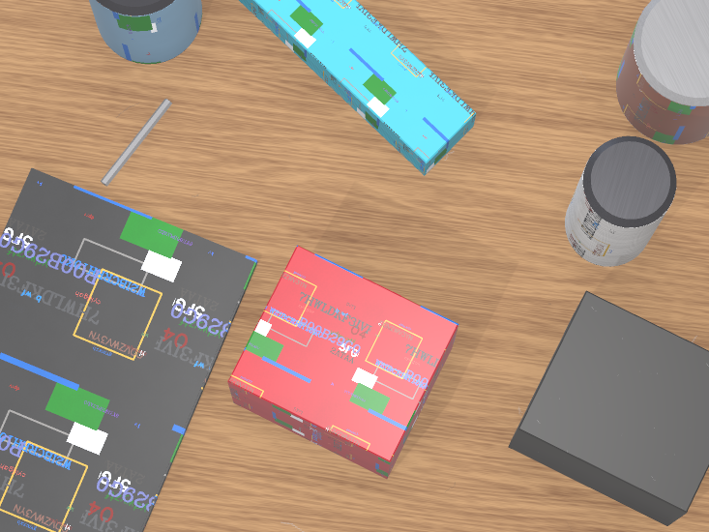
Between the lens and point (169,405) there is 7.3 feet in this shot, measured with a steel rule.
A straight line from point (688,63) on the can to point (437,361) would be 1 foot long.
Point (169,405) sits 7.3 feet from the camera.
